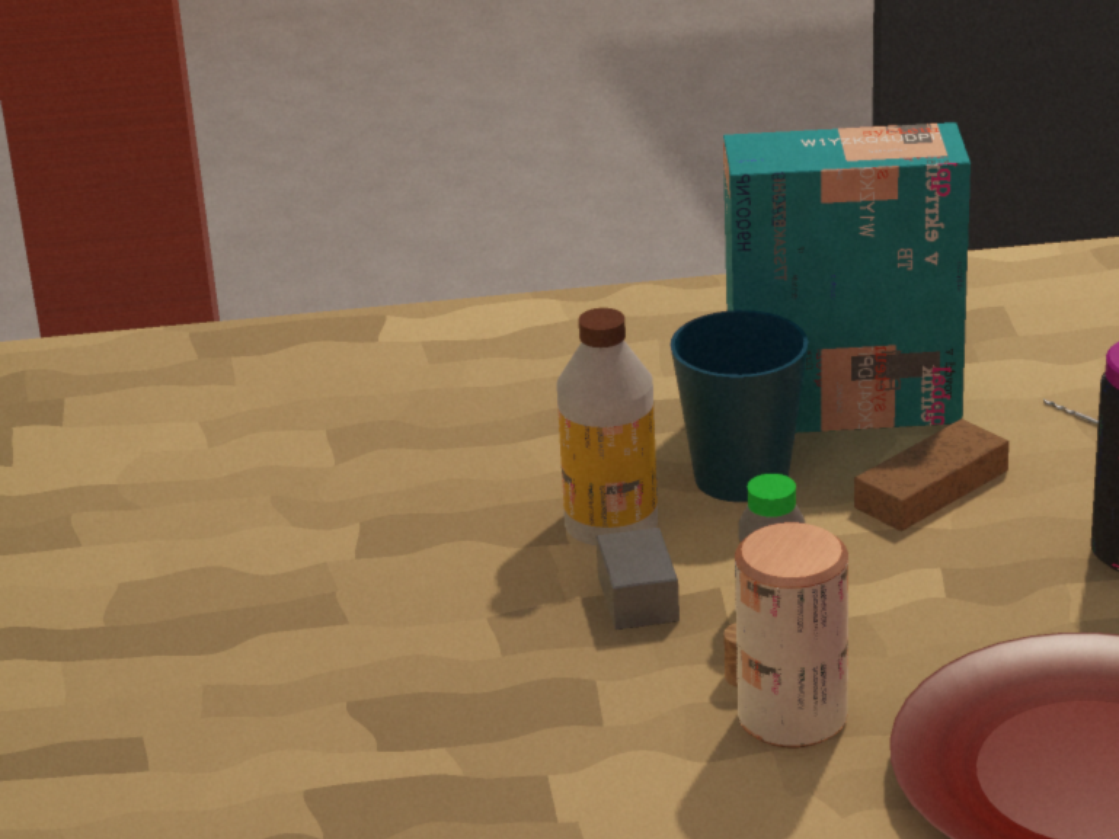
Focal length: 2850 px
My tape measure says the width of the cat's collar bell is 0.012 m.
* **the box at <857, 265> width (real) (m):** 0.16
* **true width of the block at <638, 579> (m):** 0.05
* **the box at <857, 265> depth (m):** 1.94
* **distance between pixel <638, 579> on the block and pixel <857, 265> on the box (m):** 0.29
